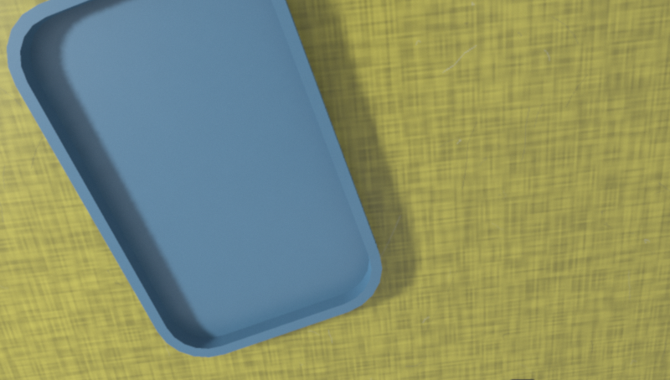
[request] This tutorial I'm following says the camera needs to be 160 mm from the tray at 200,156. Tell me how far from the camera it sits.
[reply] Its depth is about 209 mm.
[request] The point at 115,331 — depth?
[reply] 237 mm from the camera.
